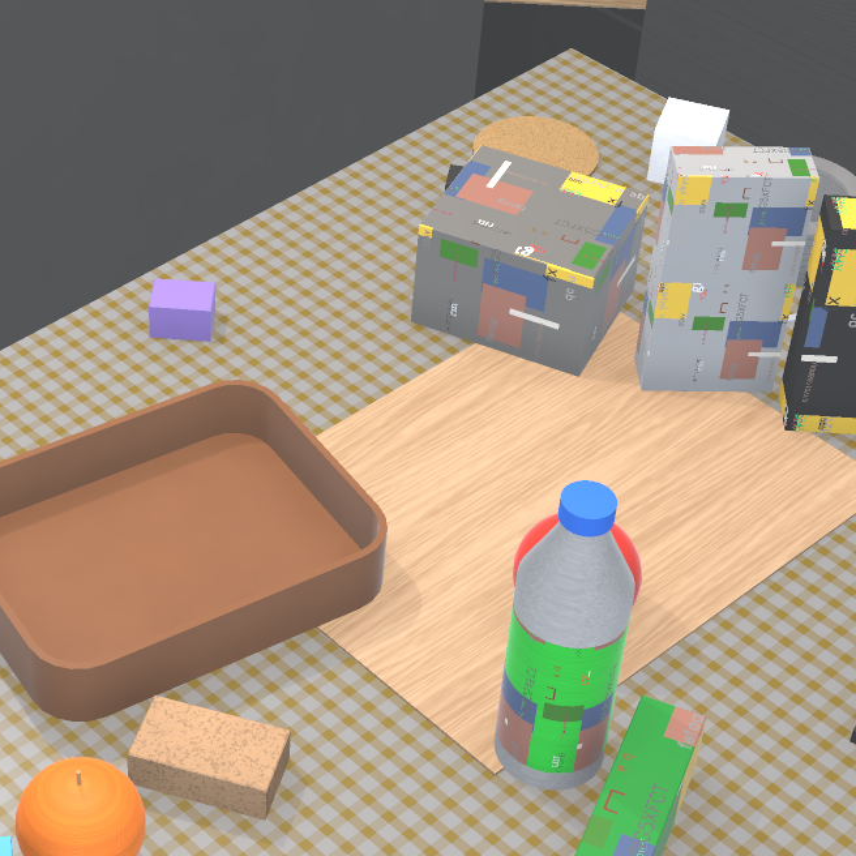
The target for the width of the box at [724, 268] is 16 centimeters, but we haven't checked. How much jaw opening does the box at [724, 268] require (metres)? 0.1 m
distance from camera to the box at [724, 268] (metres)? 1.51 m
